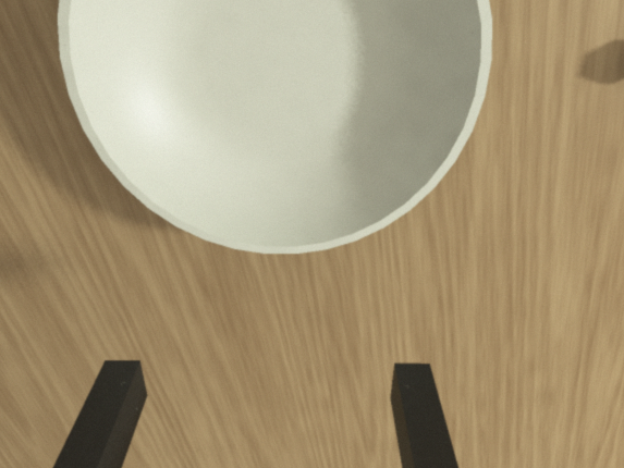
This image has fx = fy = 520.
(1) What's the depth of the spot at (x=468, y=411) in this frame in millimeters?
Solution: 265 mm
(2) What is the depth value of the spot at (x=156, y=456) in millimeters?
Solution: 284 mm
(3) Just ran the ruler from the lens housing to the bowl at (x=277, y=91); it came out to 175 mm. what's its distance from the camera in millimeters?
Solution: 175 mm
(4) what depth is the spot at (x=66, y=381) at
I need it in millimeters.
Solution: 253 mm
